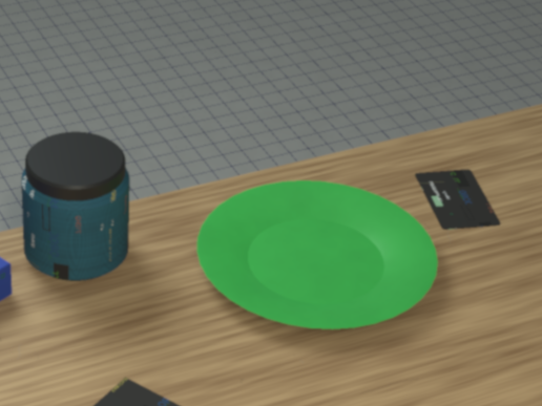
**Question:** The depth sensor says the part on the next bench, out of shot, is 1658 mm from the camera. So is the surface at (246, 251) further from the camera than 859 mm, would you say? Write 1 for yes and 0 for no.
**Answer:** 1

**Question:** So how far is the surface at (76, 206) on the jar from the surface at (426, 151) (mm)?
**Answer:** 387

